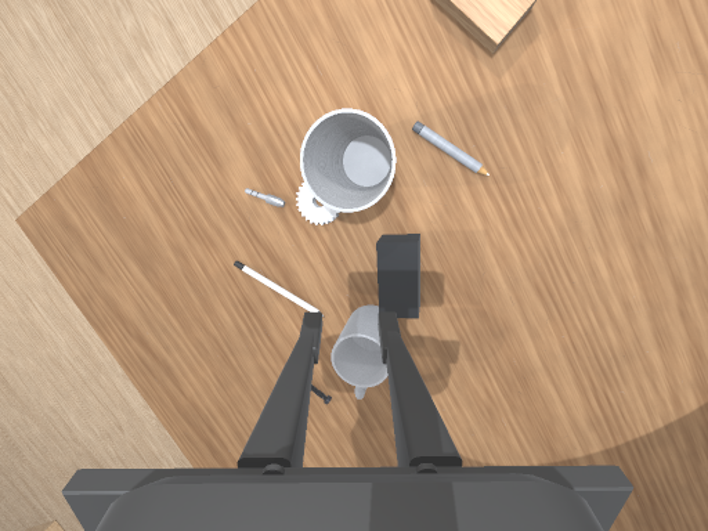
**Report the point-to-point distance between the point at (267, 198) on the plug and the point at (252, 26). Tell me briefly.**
Close to 0.182 m.

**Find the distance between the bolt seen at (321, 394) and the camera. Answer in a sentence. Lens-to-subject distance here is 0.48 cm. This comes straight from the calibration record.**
It looks closer to 0.481 m, so I'd double-check that 0.48 cm.

